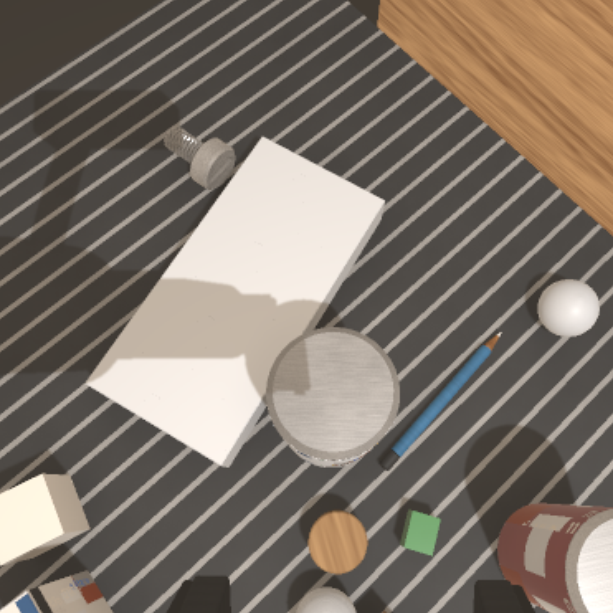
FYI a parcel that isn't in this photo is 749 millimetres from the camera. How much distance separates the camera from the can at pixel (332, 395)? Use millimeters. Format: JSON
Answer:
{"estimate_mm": 303}
